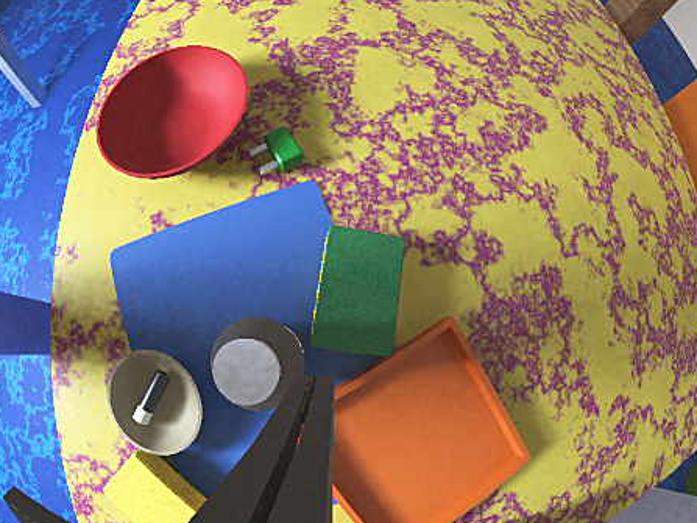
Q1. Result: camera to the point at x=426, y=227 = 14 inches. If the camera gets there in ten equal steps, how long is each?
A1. 1.4 inches

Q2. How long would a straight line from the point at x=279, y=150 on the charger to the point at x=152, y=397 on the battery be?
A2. 10.5 inches

